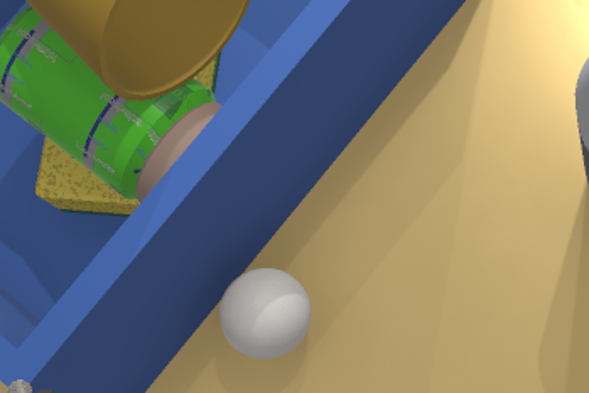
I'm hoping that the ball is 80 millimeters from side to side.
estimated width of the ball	41 millimeters
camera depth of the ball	687 millimeters
